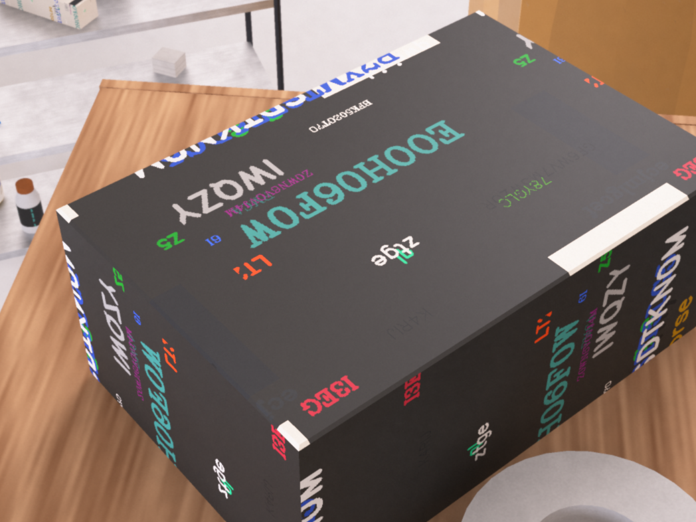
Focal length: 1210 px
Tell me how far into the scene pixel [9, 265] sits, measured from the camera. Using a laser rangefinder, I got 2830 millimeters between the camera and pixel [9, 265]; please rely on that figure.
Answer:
2830 millimeters
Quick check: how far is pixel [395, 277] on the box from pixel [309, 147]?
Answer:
approximately 77 millimeters
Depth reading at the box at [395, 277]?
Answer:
approximately 401 millimeters
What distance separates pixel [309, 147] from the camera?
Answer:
approximately 453 millimeters
